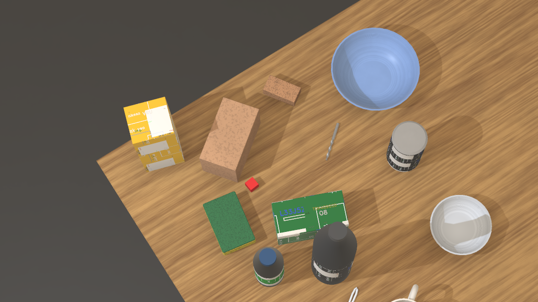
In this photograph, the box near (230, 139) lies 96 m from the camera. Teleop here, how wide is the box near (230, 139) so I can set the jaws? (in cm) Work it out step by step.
96 m can't be right, so I'll go by the picture.
Distance ≈ 196.7 cm
Edges: (209, 131), (250, 147)
Size in the image = sqrt((250 - 209)^2 + (147 - 131)^2) = 44 px
Focal length ≈ 1050 px
Actual size = distance * size in the image / focal length = 196.7 * 44 / 1050 = 8.2 cm
